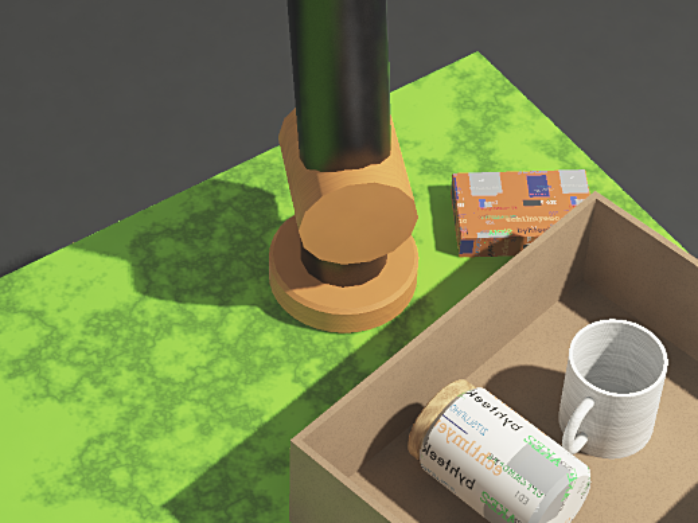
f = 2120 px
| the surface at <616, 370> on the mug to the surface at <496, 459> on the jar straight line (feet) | 0.6 |
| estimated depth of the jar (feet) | 5.9 |
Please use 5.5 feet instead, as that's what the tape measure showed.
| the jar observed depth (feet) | 5.5 |
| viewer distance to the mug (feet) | 5.9 |
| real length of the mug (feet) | 0.4 |
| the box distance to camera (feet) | 6.3 |
